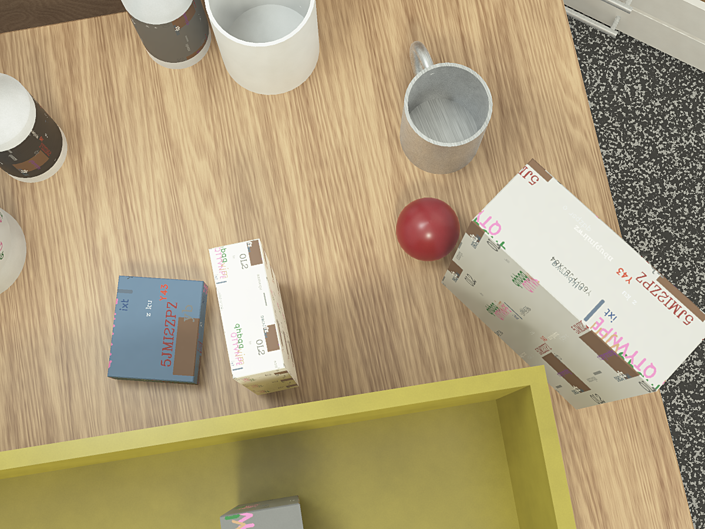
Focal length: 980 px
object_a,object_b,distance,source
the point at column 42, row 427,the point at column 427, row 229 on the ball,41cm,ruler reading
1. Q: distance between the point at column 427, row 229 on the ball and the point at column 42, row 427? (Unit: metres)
0.41 m.
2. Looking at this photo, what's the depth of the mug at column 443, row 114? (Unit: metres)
Approximately 0.987 m.
